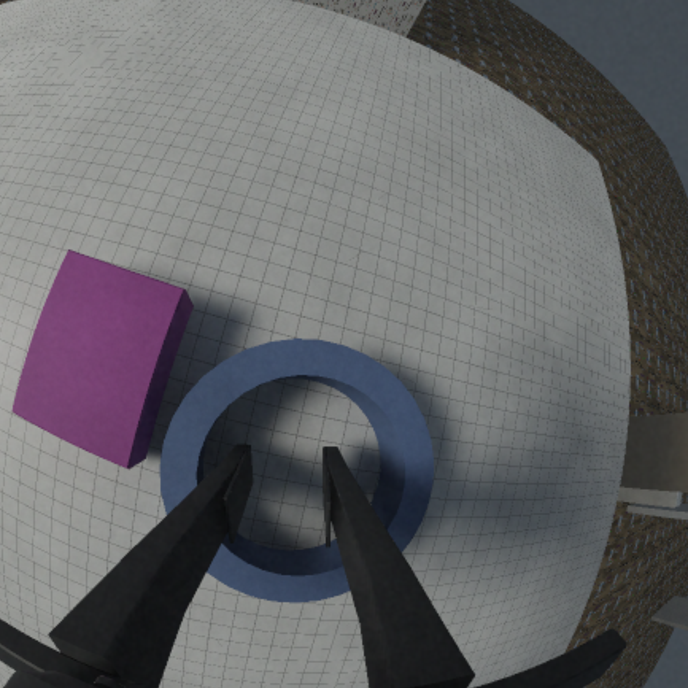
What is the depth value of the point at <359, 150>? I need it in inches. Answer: 6.7
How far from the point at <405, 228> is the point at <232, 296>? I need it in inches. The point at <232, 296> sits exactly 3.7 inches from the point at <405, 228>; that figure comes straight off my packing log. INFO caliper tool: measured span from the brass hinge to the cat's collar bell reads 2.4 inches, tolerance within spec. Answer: 3.7
